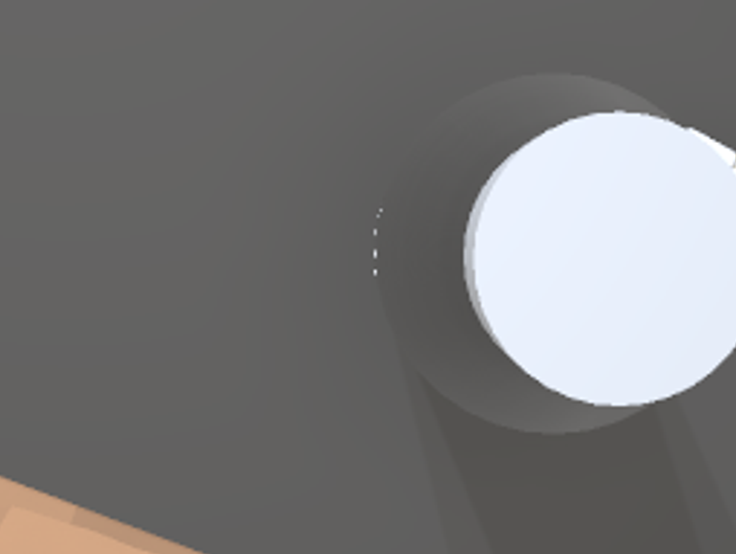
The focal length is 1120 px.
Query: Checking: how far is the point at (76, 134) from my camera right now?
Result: about 9.8 in
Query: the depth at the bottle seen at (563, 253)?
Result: about 4.4 in
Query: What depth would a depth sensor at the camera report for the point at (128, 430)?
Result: about 9.9 in
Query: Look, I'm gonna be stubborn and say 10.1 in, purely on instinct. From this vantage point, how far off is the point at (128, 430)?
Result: about 9.9 in
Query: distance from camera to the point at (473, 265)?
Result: about 4.4 in
